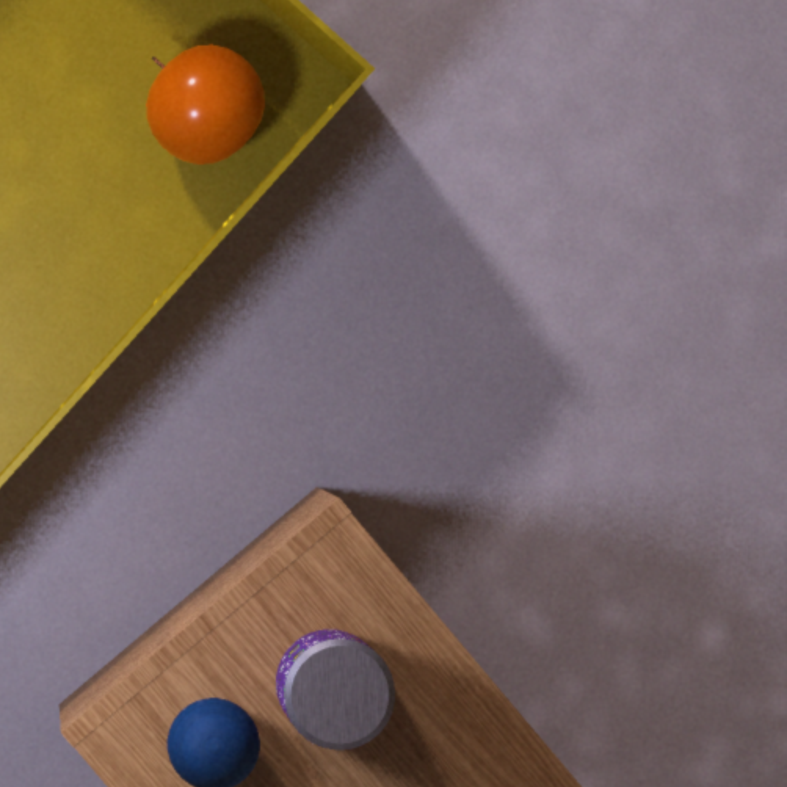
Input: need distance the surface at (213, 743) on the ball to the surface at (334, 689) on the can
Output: ~0.1 m.
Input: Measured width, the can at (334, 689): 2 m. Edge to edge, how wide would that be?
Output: 2 m can't be right. It looks like about 0.08 m.
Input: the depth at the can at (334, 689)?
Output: ~3.34 m.
